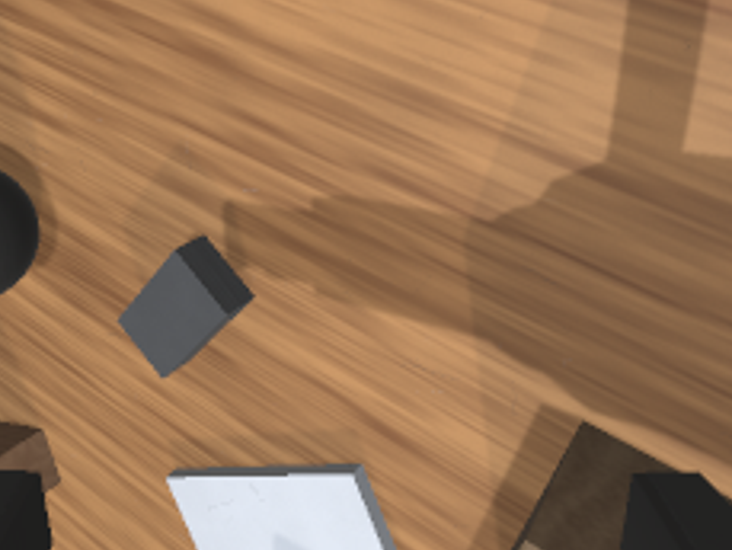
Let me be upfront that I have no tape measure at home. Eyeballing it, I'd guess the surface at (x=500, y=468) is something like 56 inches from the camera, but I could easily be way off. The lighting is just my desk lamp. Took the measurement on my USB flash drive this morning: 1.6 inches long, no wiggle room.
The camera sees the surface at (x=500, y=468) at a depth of 9.1 inches.
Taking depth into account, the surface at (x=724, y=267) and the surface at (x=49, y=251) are 9.7 inches apart.
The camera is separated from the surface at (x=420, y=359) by 9.1 inches.
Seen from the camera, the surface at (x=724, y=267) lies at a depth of 7.1 inches.
